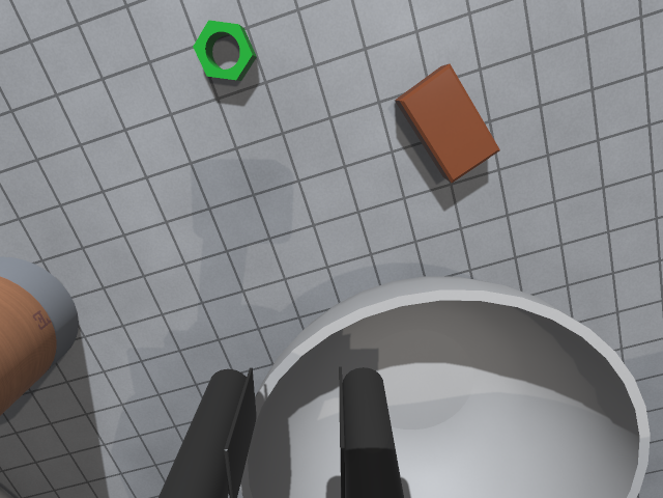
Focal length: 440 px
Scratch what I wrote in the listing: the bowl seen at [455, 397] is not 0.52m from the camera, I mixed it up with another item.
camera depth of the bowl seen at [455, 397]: 0.182m
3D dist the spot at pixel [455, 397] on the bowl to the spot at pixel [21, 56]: 0.202m
